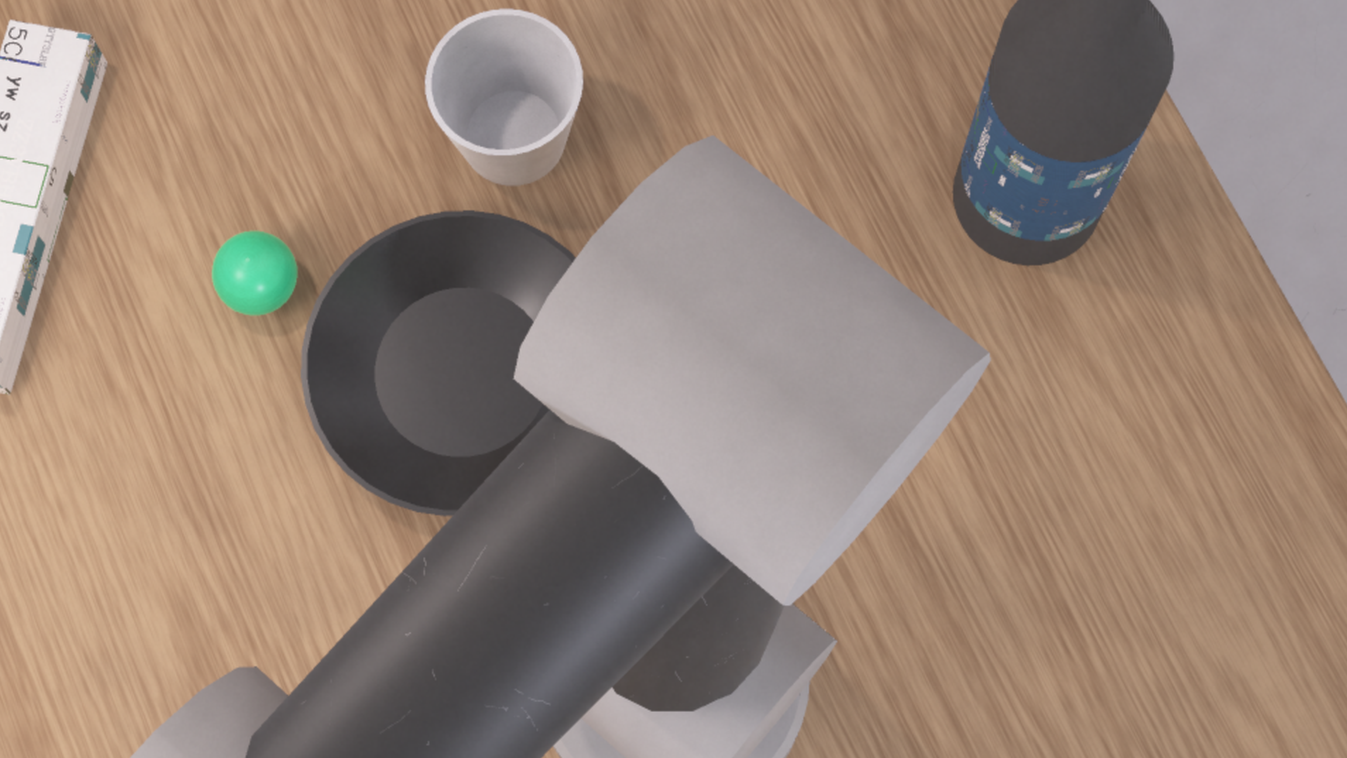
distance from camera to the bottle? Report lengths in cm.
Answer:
102.9 centimetres
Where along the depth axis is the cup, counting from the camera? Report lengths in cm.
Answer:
125.8 centimetres
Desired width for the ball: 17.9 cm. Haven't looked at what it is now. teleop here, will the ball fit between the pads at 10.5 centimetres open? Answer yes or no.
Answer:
yes
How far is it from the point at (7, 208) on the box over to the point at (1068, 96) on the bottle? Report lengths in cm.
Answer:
53 centimetres
